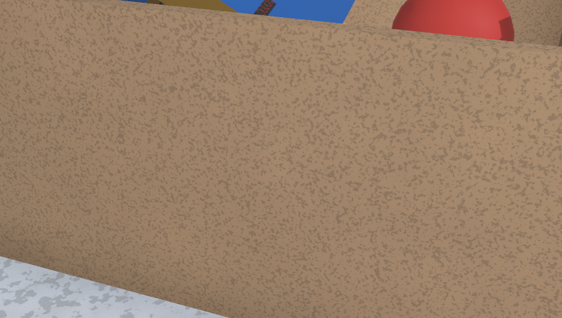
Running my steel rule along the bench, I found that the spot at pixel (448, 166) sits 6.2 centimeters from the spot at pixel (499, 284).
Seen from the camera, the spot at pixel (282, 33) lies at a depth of 24.6 centimeters.
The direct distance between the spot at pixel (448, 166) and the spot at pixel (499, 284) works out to 6.2 centimeters.
